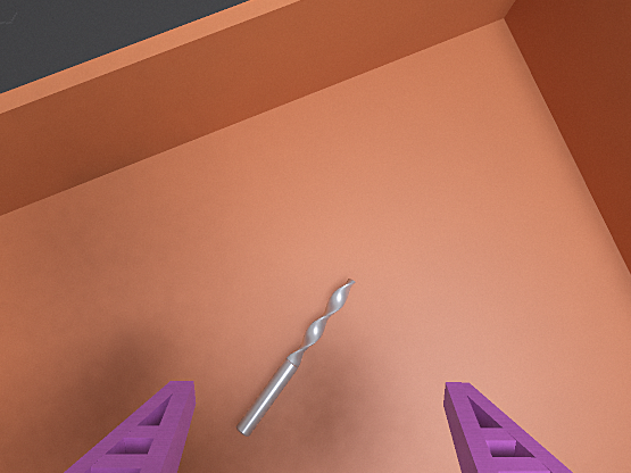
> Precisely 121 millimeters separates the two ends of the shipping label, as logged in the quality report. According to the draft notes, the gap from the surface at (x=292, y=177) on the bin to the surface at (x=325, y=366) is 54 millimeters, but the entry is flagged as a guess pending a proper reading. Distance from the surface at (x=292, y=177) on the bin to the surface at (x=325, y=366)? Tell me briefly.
About 70 millimeters.
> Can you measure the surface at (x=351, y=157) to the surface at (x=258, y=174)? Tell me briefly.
roughly 35 millimeters
